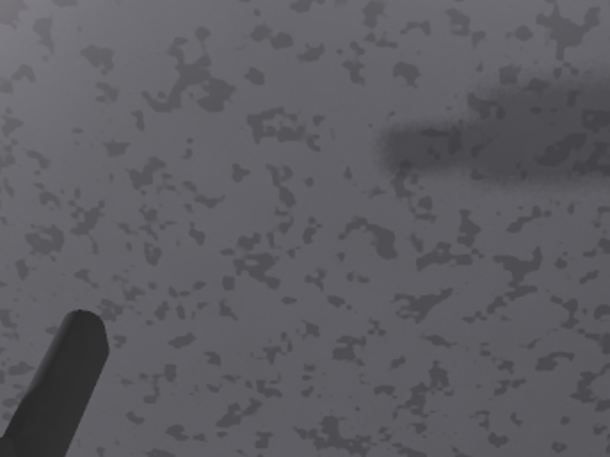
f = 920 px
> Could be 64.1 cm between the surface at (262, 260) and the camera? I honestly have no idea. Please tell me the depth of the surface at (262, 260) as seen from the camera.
Estimated at 19.9 cm.
